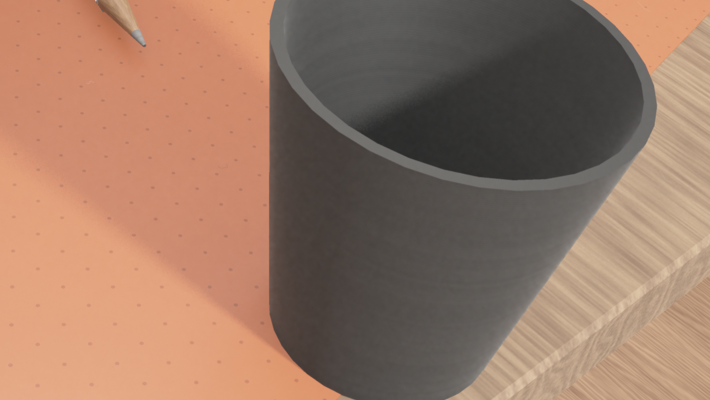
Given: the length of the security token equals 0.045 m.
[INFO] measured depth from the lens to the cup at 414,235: 0.253 m
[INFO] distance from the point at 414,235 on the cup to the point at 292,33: 0.059 m
